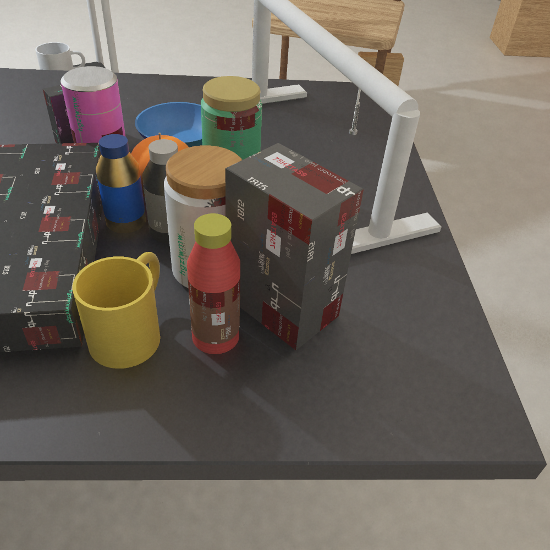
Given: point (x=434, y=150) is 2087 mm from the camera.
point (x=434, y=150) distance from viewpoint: 2087 mm
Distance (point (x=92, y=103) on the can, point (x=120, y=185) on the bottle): 131 mm
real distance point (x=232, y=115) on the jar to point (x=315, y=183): 233 mm
